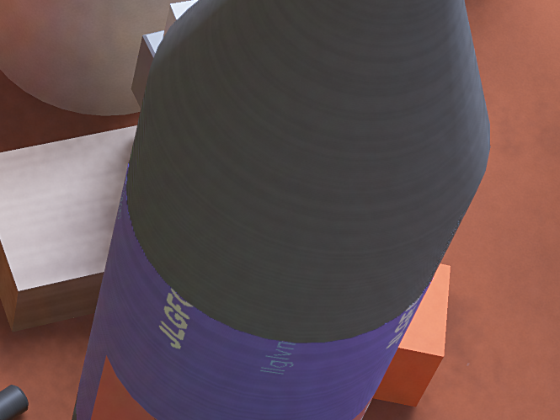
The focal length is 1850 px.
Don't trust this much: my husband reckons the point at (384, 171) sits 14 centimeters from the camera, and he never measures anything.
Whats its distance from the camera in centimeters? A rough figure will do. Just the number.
37
